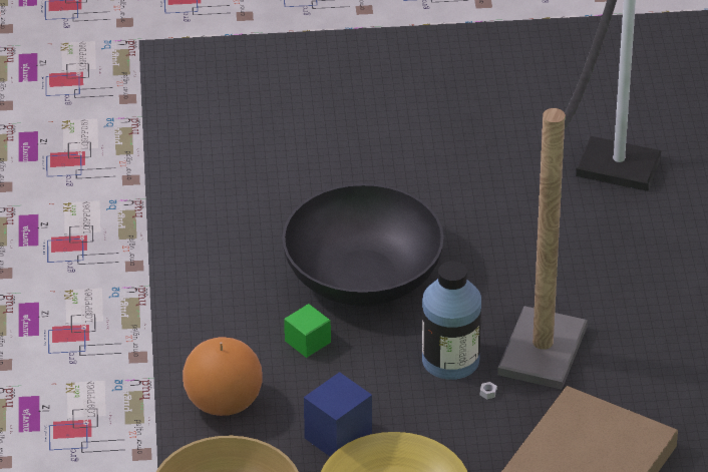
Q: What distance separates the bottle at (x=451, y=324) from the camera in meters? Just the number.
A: 3.34
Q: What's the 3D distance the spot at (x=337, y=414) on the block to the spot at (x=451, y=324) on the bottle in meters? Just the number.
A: 0.16
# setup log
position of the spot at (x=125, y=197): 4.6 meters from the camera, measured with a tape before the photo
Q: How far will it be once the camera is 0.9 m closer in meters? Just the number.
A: 3.7
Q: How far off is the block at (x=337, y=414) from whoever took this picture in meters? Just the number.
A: 3.28
